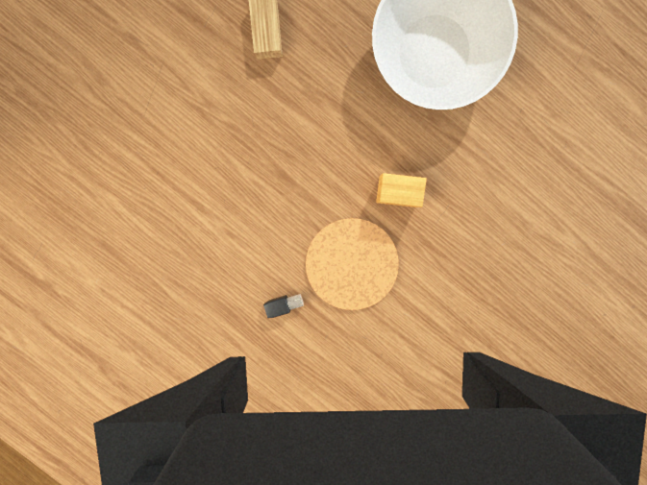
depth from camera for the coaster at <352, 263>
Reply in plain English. The camera is 38.1 cm from the coaster at <352, 263>.
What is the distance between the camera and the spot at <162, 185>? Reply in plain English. 38.6 cm, roughly.
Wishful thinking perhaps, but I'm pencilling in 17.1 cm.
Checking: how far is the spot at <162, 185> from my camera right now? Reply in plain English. 38.6 cm, roughly.
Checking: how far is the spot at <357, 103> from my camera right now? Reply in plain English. Roughly 37 cm from the viewpoint.
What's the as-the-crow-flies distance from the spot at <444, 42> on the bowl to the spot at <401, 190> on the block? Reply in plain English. roughly 15.2 cm
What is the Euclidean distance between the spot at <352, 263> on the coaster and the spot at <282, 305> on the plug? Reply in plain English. approx 8.4 cm
